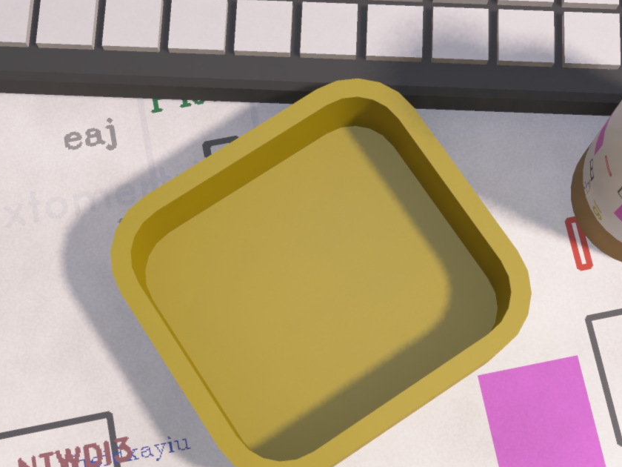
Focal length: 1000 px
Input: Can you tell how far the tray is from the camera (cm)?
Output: 28.7cm
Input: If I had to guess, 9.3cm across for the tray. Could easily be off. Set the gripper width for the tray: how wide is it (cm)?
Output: 9.4cm
